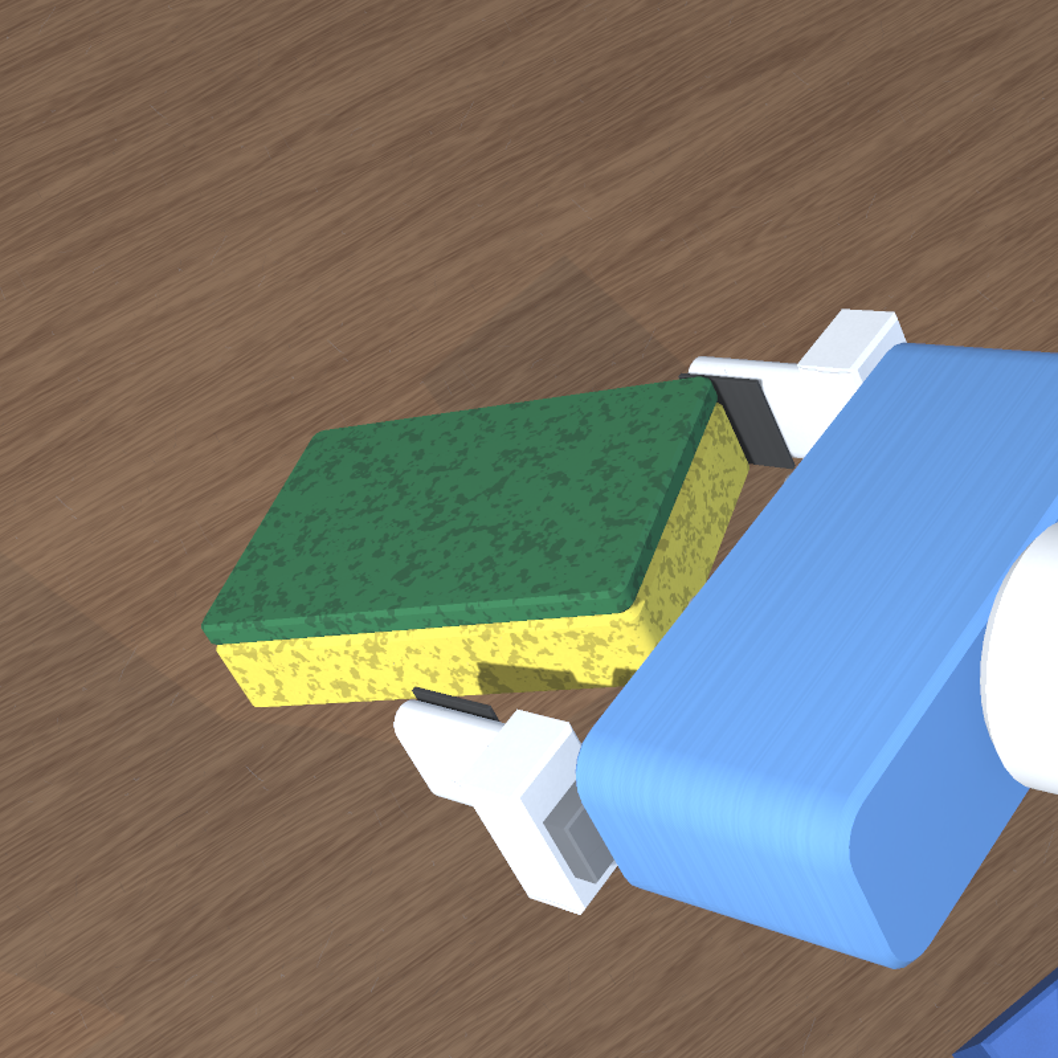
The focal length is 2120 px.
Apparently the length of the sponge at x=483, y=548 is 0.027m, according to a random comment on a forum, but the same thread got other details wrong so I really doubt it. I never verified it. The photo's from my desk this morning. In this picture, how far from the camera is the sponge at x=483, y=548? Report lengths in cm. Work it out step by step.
Actual size ≈ 11.2 cm
Endpoints: (217, 594), (728, 521)
Size in pixels = √((728 - 217)² + (594 - 521)²) = 516 px
Depth = focal length × actual size / size in pixels = 2120 × 11.2 / 516 = 46.0 cm
